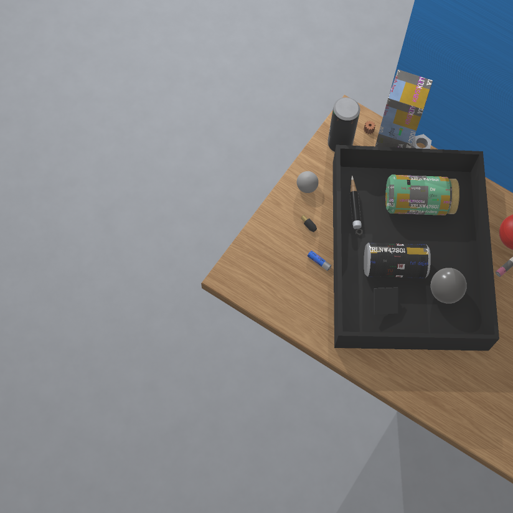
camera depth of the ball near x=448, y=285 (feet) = 5.2
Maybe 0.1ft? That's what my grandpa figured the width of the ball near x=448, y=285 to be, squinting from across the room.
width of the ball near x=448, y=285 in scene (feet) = 0.2
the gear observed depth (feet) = 5.8
